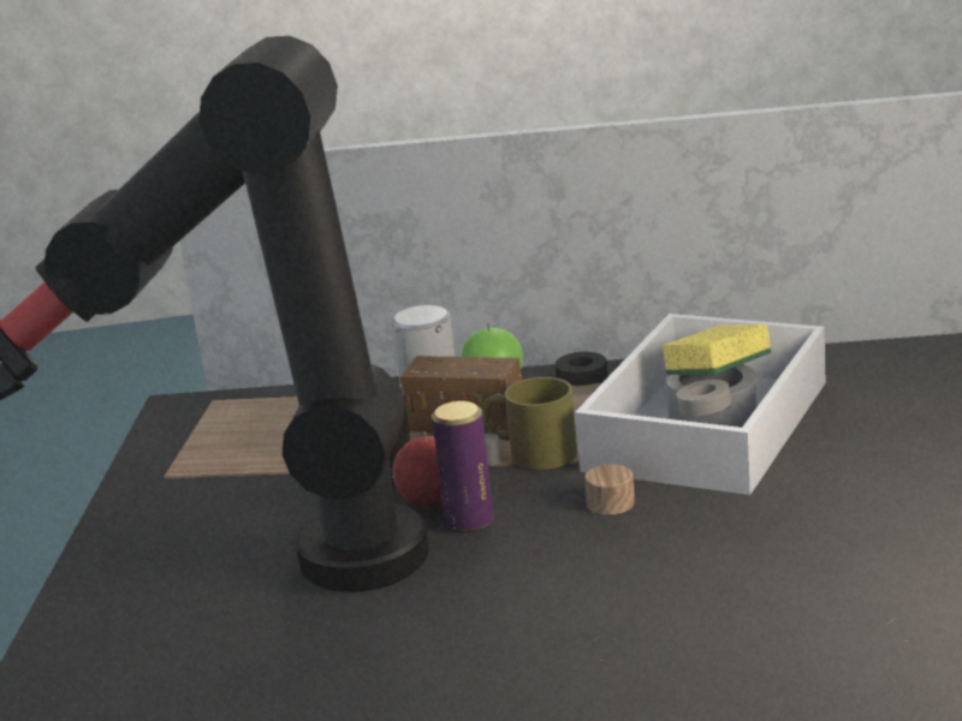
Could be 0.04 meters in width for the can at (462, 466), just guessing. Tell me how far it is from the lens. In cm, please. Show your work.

True size: about 5.2 cm
Opposite edges: (438, 470), (487, 463)
Size in the image = sqrt((487 - 438)^2 + (470 - 463)^2) = 49 px
Focal length: about 1580 px
Distance from the camera = focal length * true size / size in the image = 1580 * 5.2 / 49 = 167.7 cm
